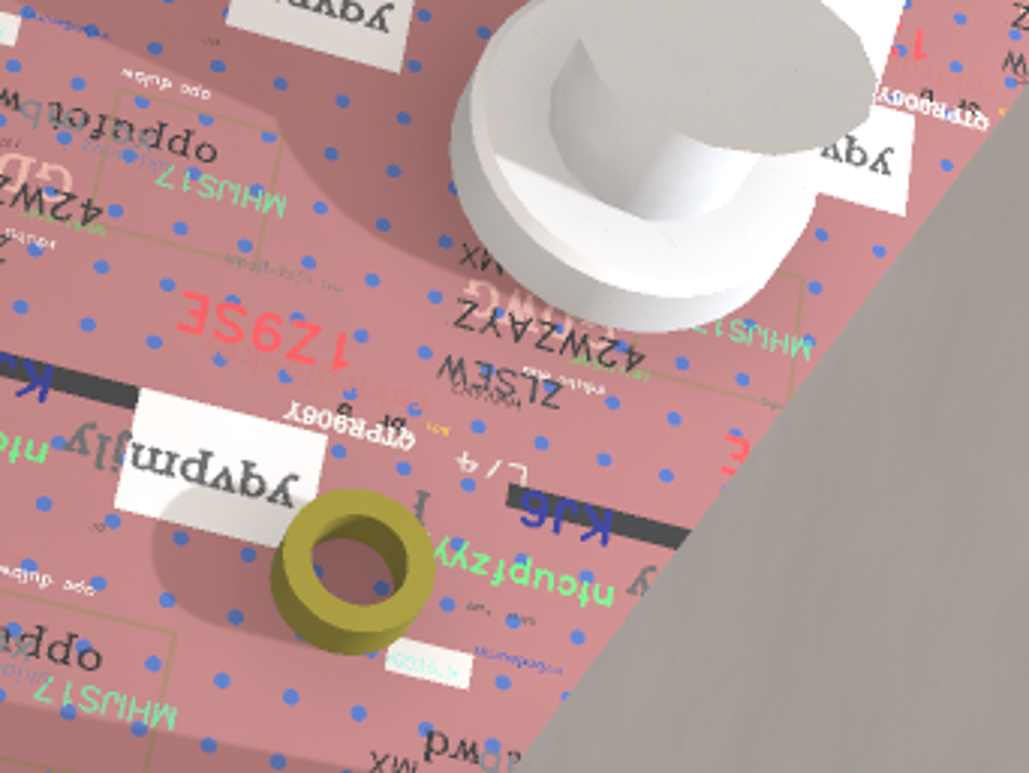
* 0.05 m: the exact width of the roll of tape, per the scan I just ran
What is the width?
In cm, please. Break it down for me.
True size = 5.0 cm (as stated)
There's nothing to calculate: the width is 5.0 cm.
